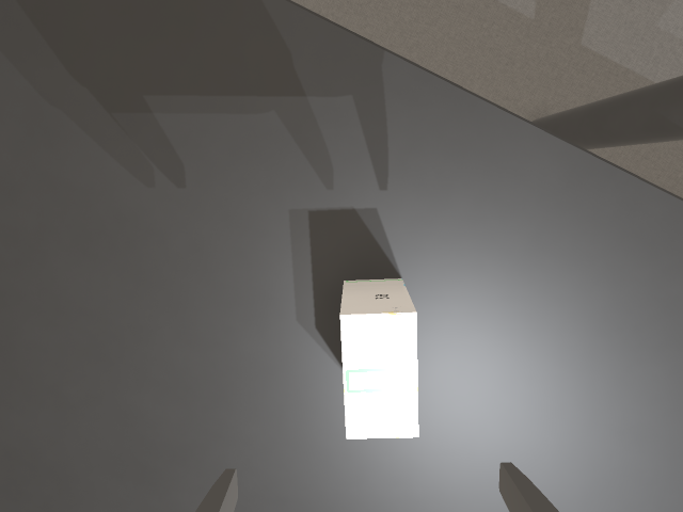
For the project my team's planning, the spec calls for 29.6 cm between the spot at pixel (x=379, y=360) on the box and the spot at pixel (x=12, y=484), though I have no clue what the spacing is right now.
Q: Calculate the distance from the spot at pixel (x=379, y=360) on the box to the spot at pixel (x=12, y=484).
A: My estimate is 32.6 cm.
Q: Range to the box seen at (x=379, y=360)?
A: That's 23.7 cm.
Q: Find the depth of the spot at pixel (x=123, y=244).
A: The depth is 30.9 cm.
